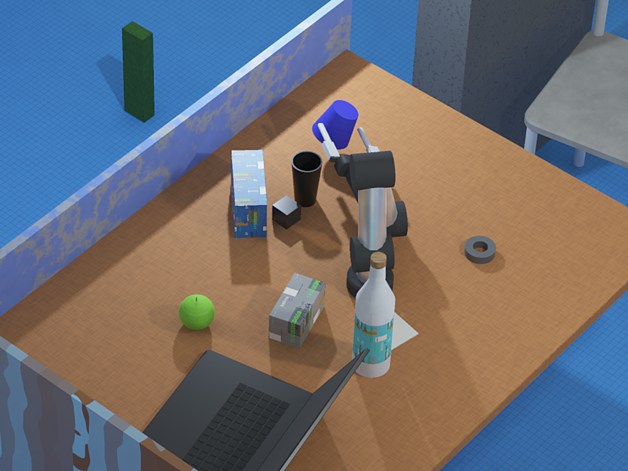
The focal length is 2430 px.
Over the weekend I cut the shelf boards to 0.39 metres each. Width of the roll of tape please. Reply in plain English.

Around 0.07 metres, I'd say.

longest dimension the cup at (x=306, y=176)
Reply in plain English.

Maybe 0.12 metres.

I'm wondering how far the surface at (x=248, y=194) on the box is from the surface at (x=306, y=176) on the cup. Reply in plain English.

Around 0.13 metres.

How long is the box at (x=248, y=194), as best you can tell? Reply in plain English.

Probably 0.19 metres.

